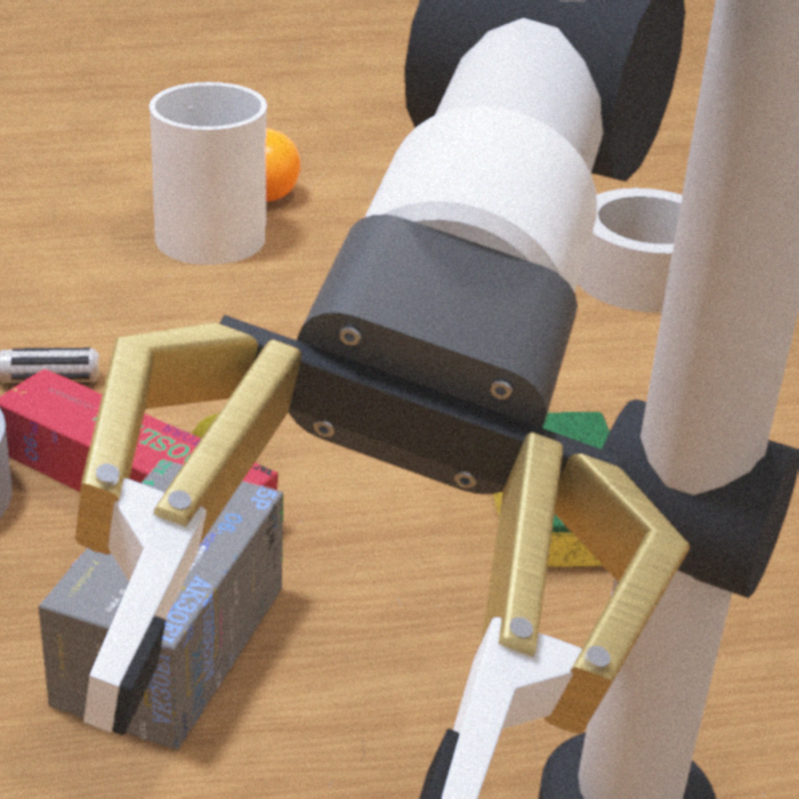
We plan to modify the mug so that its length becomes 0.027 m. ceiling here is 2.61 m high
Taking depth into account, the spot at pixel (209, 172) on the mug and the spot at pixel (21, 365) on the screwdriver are 0.212 m apart.
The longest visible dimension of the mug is 0.138 m.
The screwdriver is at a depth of 0.961 m.
